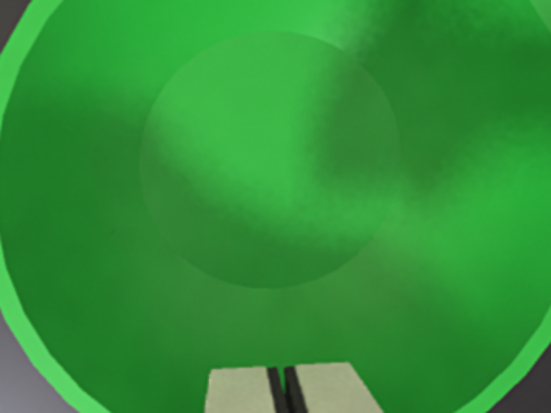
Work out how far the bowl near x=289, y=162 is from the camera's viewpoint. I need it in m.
0.142 metres

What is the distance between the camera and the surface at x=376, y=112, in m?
0.142 metres

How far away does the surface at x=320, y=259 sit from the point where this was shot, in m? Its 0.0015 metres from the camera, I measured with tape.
Roughly 0.147 metres. The 0.0015 metres figure must have the wrong number or unit.

